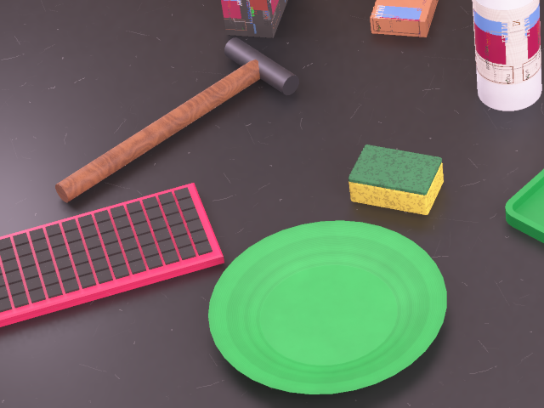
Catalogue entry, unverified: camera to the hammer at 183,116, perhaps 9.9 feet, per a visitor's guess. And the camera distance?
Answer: 7.8 feet.
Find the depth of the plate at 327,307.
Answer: 7.1 feet.
